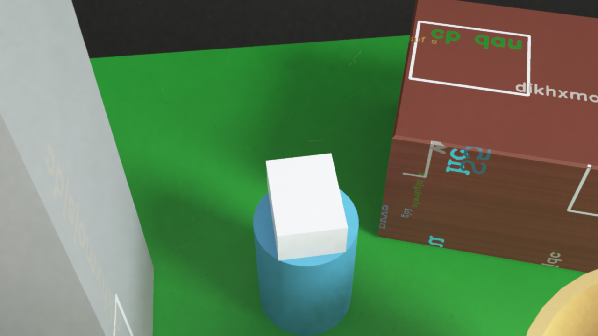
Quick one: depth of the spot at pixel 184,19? 54.1 centimeters
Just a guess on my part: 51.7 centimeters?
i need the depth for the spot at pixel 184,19 54.1 centimeters
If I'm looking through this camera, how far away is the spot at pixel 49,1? 14.5 centimeters
